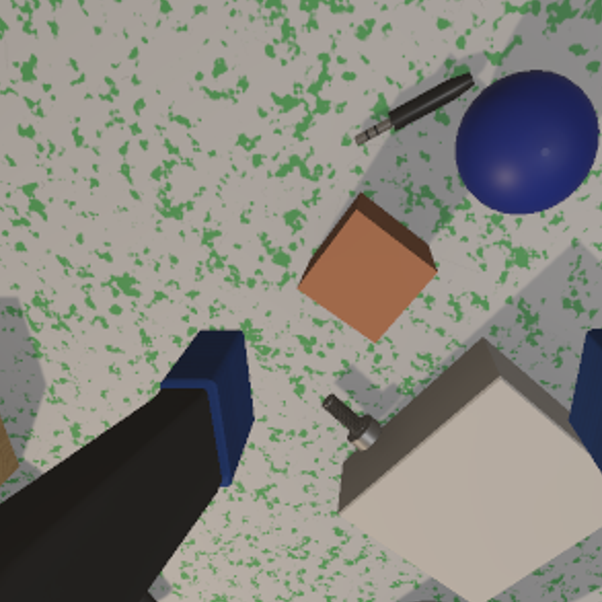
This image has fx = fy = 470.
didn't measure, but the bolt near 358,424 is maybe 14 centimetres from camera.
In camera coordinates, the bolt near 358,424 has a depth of 20.8 centimetres.
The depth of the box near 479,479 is 18 centimetres.
